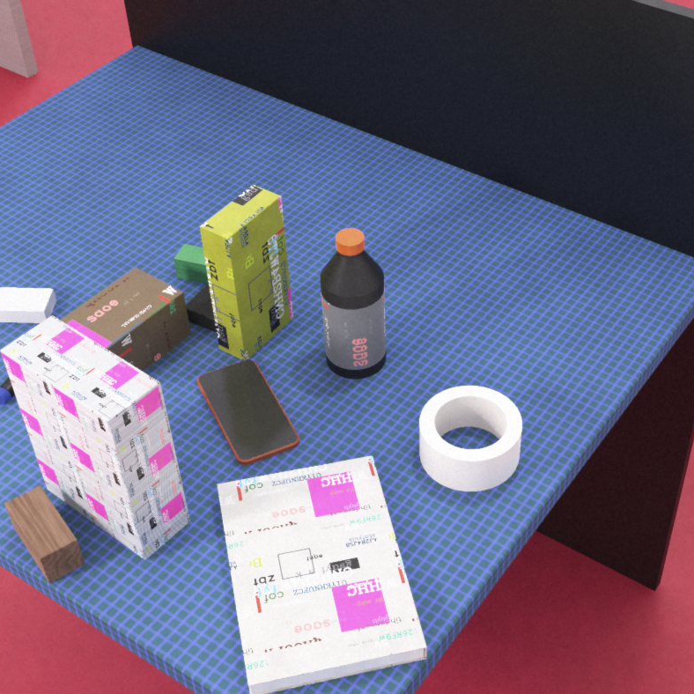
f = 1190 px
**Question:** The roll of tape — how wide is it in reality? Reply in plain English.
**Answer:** It's about 4.1 inches across.

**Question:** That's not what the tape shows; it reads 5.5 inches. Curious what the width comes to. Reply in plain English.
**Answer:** From what you told me, 5.5 inches.

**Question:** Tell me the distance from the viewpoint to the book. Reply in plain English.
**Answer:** 59.5 inches from the camera.

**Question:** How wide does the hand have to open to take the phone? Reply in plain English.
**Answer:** 3.6 inches wide.

